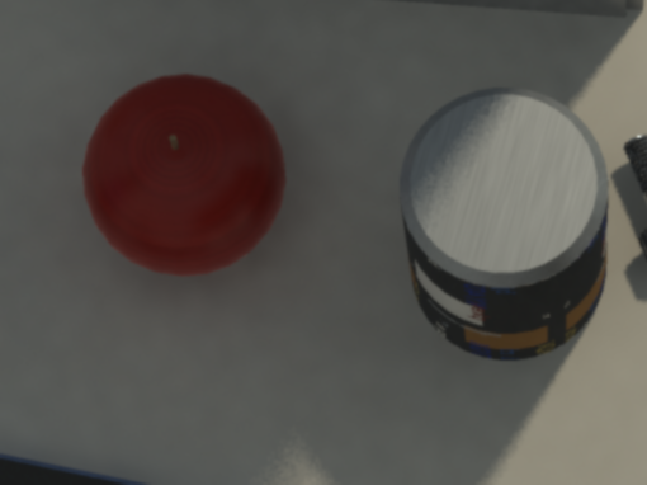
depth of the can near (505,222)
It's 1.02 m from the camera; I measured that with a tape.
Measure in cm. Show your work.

Depth ≈ 102.0 cm (given)
There's nothing to calculate: the depth is 102.0 cm.
